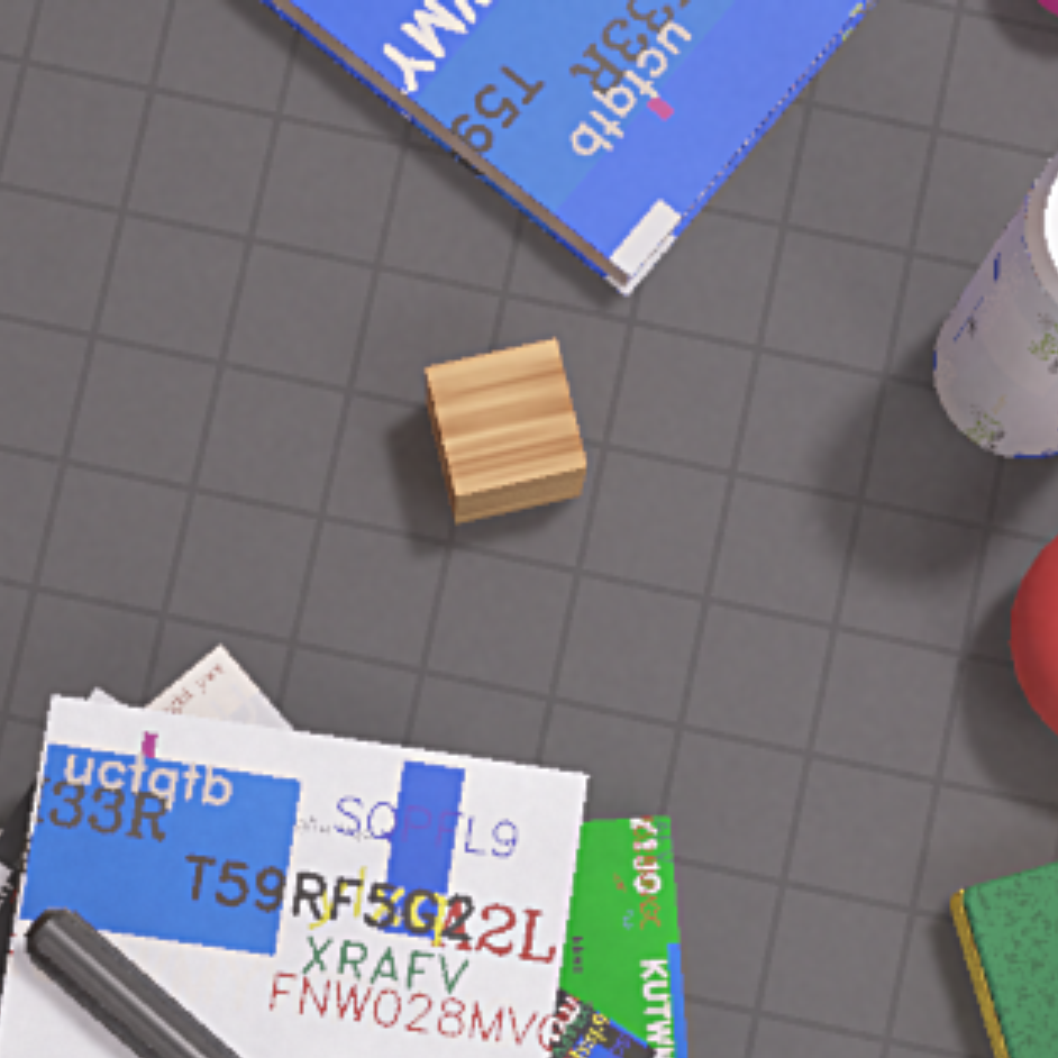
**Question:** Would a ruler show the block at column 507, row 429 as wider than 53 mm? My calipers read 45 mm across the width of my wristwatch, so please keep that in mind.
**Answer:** no

